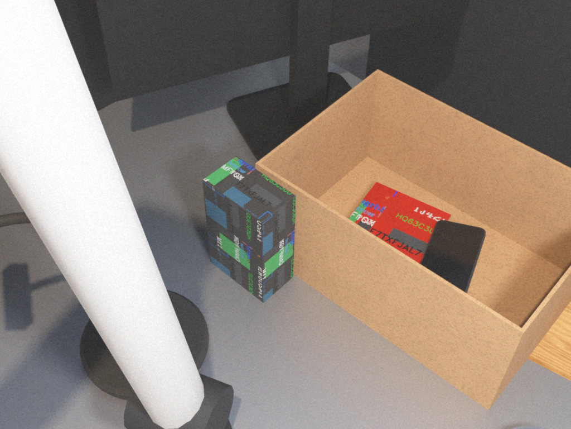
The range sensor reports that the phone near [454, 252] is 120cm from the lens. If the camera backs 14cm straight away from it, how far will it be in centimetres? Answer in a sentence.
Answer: That comes to 134cm.
